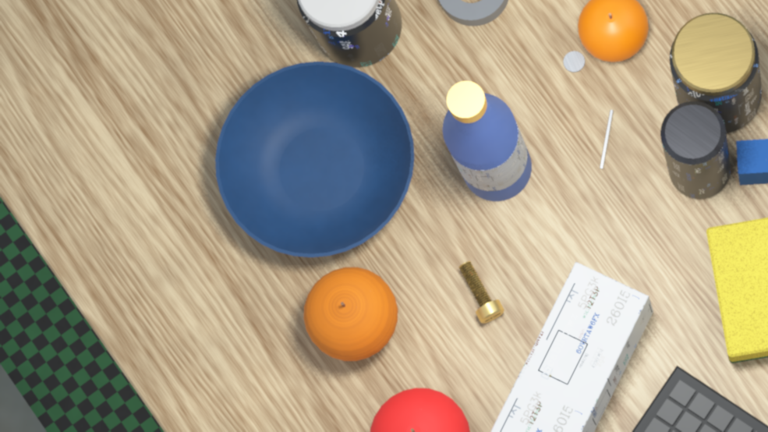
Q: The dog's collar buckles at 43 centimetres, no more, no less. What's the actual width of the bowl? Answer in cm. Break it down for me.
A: Depth ≈ 262.1 cm
Opposite edges: (244, 230), (385, 88)
Span in pixels = √((385 - 244)² + (230 - 88)²) = 200 px
Focal length ≈ 3080 px
Physical span = depth · span in pixels / focal length = 262.1 · 200 / 3080 = 17.0 cm
